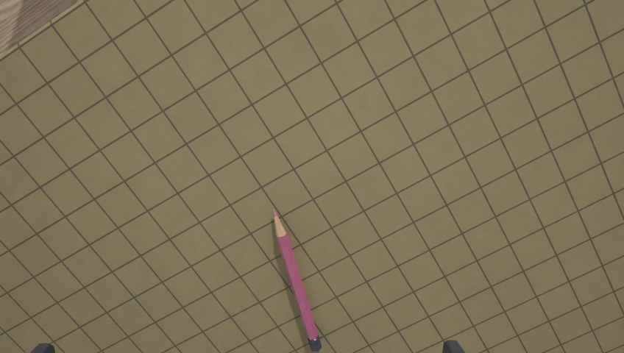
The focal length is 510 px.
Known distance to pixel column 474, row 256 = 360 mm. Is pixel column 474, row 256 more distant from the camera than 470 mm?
No

